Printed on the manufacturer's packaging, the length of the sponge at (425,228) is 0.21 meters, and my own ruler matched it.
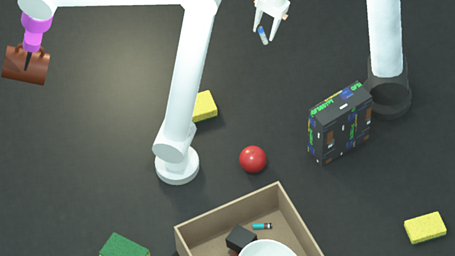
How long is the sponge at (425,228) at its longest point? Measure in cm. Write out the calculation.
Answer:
Actual size ≈ 21.0 cm (given)
No estimate is needed, so the answer is 21.0 cm.
